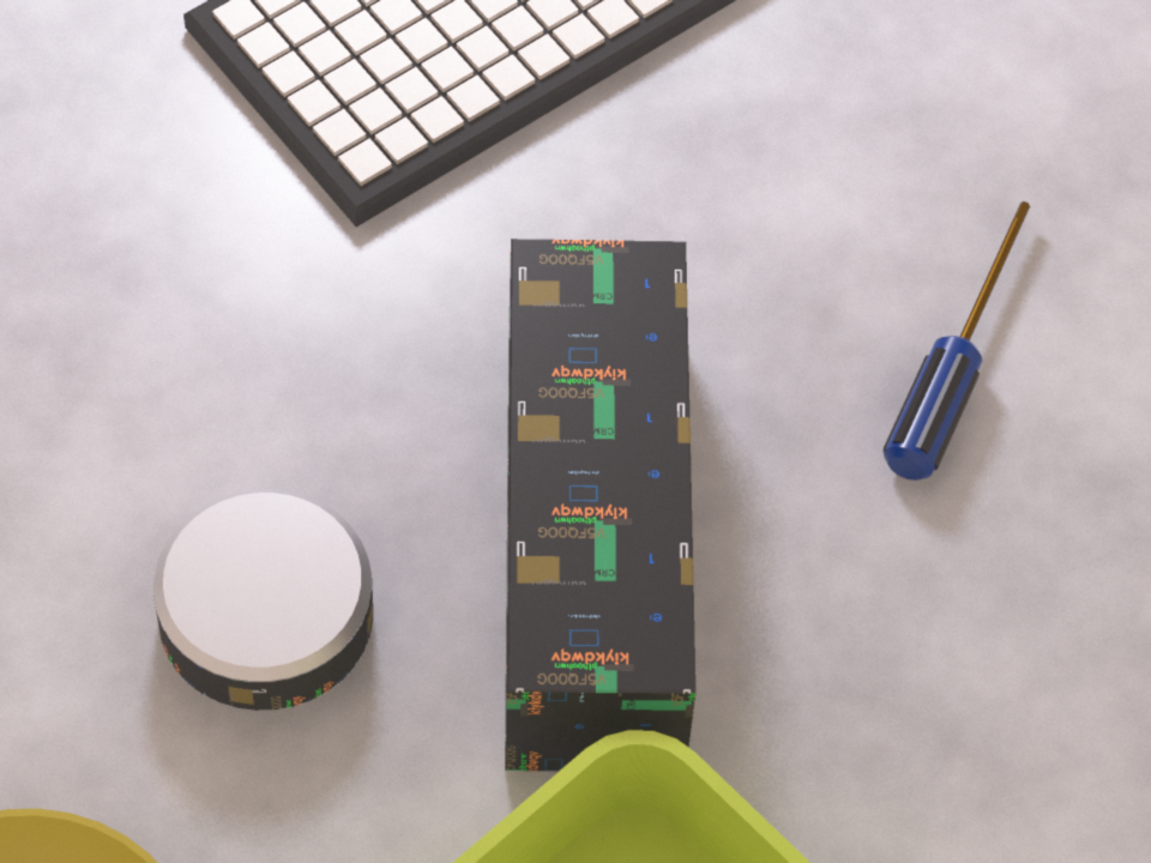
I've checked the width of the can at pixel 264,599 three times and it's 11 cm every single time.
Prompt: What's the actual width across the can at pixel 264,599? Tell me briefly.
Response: It's 11 cm, as stated.

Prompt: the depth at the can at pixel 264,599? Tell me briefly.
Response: 177 cm from the camera.

